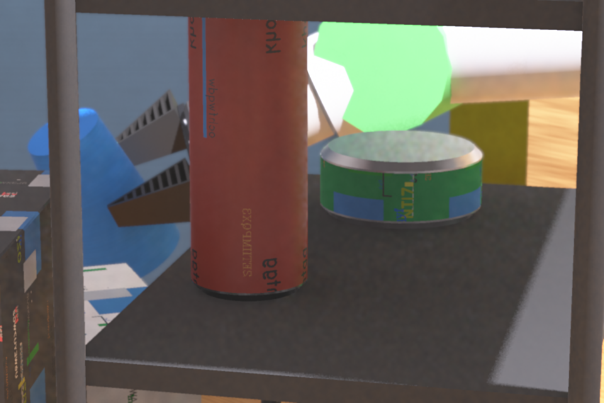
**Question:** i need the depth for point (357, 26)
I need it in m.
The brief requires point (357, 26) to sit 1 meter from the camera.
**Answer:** The camera is 1.29 meters from point (357, 26).

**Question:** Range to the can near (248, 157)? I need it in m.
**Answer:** About 0.83 meters.

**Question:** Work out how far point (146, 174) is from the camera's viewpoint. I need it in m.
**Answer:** Around 3.23 meters.

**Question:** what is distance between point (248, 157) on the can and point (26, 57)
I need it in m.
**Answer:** Somewhere around 2.41 meters.

